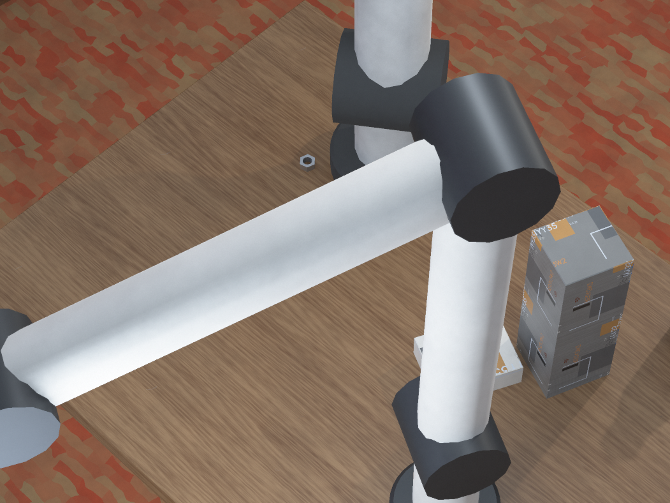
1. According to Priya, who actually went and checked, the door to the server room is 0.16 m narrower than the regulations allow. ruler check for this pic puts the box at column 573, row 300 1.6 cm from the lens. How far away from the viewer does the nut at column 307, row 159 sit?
1.91 m
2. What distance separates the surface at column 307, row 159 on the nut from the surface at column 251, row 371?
0.27 m
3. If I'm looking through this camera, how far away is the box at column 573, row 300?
I think there's been a mix-up: it looks like 1.6 m, not 1.6 cm.
